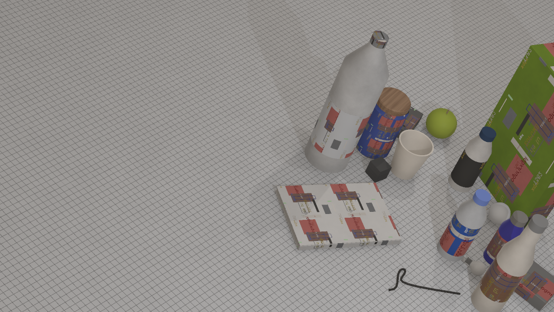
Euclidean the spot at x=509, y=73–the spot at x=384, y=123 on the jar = 0.53 m.
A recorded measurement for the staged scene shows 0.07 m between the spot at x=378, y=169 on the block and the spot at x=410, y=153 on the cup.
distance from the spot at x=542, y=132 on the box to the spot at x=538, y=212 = 0.17 m.
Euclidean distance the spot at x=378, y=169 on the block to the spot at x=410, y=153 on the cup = 0.07 m.
